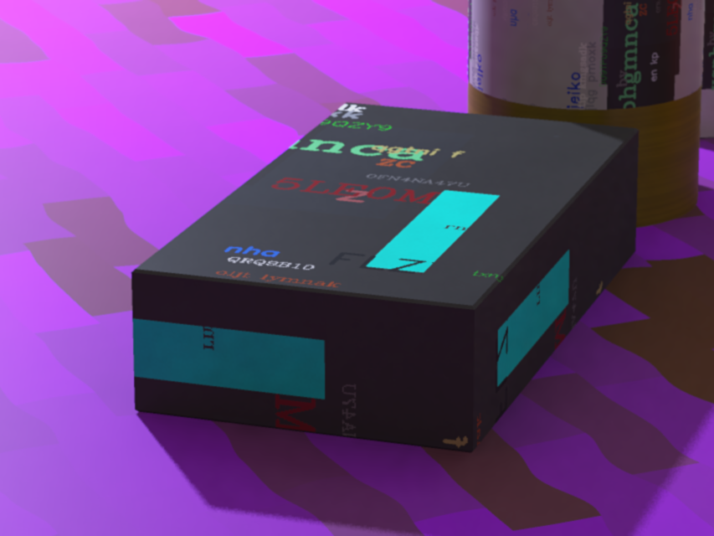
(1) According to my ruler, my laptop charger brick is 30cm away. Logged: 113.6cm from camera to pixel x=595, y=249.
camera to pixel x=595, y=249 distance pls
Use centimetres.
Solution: 113.6
